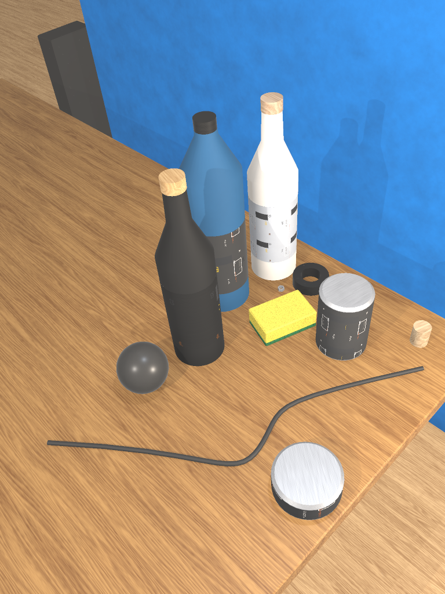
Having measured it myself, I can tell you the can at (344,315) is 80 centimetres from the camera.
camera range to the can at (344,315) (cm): 80
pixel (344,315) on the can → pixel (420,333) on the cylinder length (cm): 15.1
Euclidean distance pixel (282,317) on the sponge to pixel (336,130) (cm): 63.2
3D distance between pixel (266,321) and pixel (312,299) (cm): 12.2
